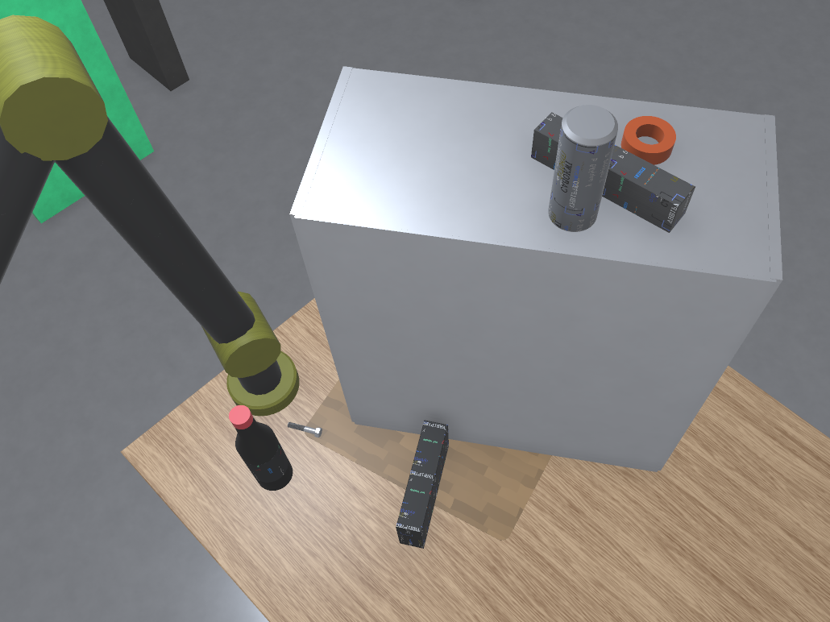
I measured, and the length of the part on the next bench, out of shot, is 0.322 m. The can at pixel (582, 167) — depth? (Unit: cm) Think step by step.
Actual span ≈ 5.2 cm
Opposite edges: (555, 162), (607, 174)
Apparent span = √((607 − 555)² + (174 − 162)²) = 53 px
Focal length ≈ 760 px
Distance = focal length × actual span ÷ apparent span = 760 × 5.2 ÷ 53 = 74.6 cm
